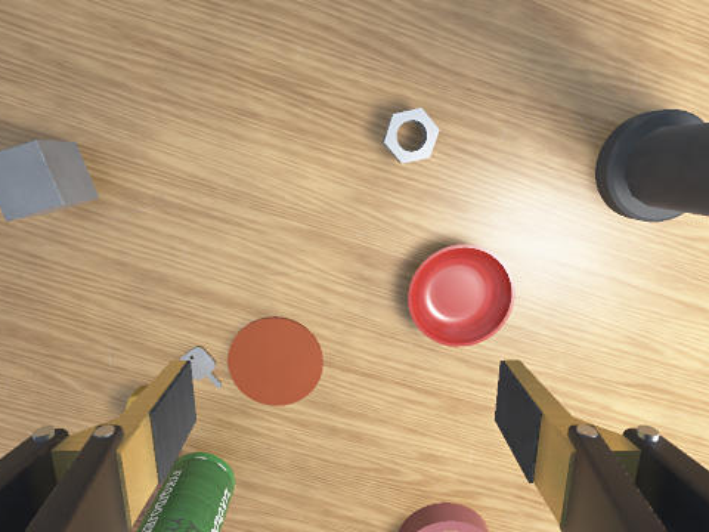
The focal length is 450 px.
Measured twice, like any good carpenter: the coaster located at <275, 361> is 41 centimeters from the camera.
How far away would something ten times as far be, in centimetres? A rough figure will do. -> Going by the figure you gave, it's 410 centimeters.
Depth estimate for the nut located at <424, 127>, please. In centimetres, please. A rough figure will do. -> 35 centimeters from the camera.
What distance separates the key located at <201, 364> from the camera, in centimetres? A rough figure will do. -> Depth: 41 centimeters.
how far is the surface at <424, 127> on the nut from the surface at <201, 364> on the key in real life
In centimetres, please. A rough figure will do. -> Straight line: 28 centimeters.
